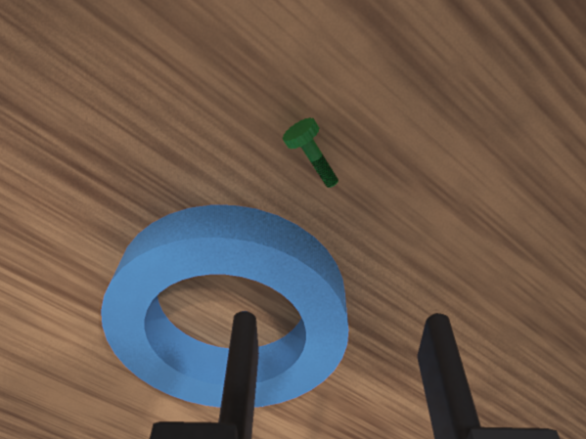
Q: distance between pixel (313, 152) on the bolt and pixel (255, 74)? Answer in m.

0.036 m

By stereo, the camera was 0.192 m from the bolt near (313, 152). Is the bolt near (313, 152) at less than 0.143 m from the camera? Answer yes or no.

No

